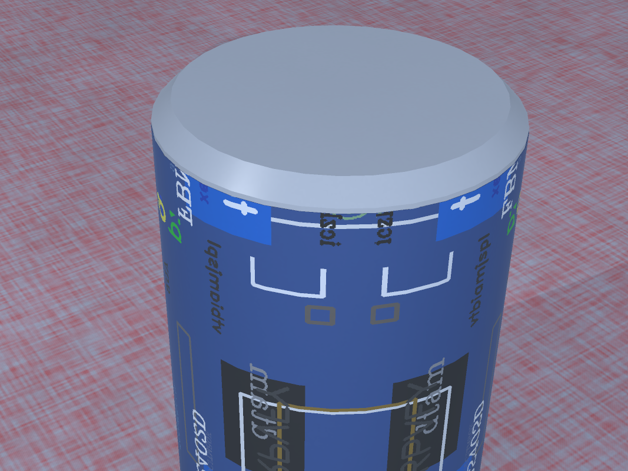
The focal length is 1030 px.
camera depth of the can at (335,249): 0.177m.
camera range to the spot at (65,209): 0.368m.
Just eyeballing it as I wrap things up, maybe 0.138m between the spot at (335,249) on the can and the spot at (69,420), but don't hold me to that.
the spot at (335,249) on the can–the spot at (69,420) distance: 0.133m.
